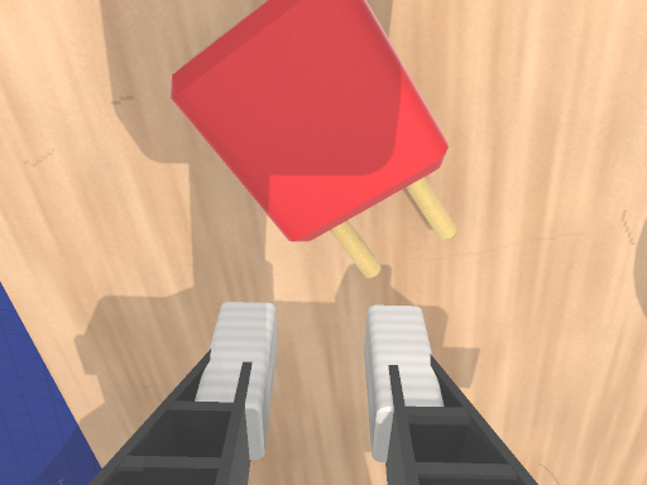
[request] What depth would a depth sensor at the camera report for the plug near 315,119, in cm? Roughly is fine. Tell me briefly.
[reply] Roughly 9 centimetres.
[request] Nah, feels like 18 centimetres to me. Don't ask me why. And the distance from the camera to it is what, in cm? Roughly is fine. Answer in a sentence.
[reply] The camera is 9 centimetres from the plug near 315,119.
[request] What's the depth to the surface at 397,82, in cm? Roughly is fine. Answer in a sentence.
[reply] It's about 9 centimetres away.
